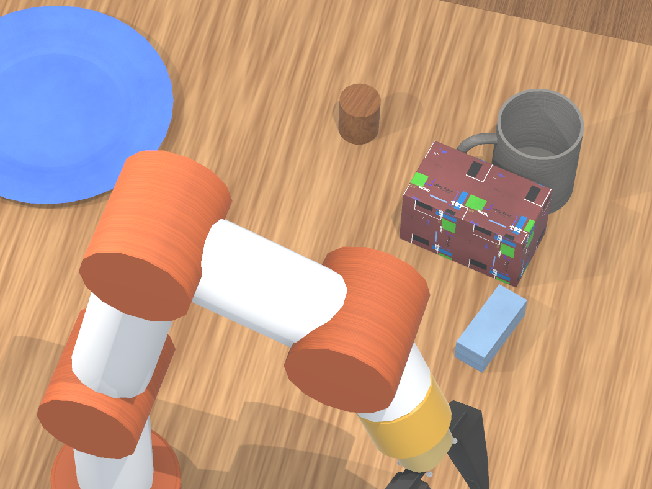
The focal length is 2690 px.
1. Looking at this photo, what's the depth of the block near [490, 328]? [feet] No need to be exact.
8 feet.
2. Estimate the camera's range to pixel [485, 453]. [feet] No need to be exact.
7 feet.
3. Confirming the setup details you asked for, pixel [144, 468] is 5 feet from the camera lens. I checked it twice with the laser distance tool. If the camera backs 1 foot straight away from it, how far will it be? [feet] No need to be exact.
6 feet.
